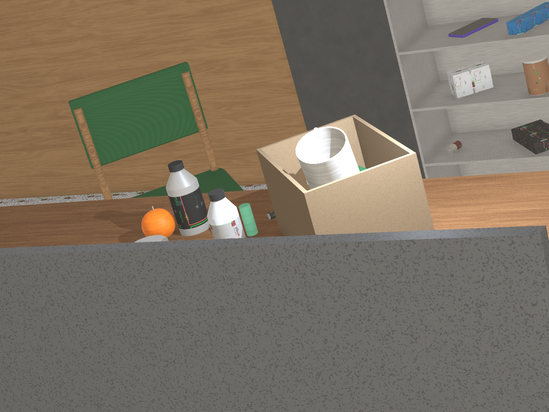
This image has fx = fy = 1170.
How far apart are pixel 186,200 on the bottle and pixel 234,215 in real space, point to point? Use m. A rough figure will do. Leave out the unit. 0.2
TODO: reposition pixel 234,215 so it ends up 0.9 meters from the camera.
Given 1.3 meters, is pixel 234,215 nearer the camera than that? No
